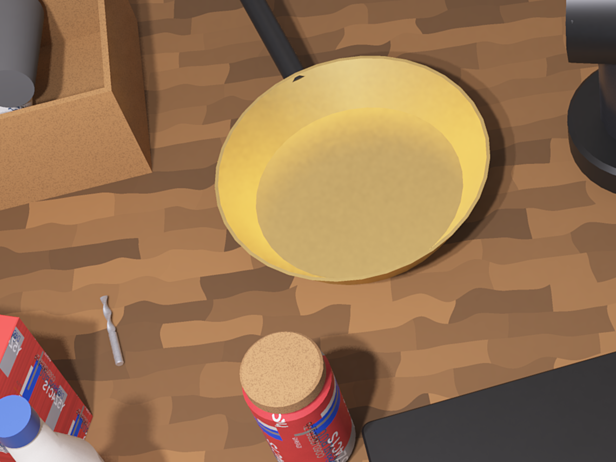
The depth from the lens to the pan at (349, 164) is 48 inches.
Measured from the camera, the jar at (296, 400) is 37.8 inches away.
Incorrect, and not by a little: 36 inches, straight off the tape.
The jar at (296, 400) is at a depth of 36 inches.
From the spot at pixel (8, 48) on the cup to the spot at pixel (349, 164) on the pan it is 12.5 inches.
